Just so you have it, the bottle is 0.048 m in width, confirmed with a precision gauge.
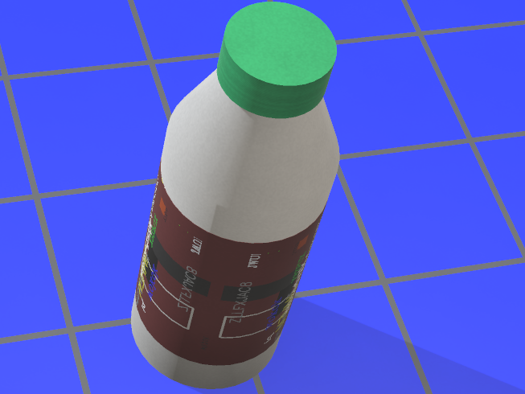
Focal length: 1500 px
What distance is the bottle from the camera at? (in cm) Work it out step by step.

True size = 4.8 cm, as given
Edge pixels: (159, 168), (319, 221)
Size in pixels = sqrt((319 - 159)^2 + (221 - 168)^2) = 169 px
Depth = focal length * true size / size in pixels = 1500 * 4.8 / 169 = 42.6 cm
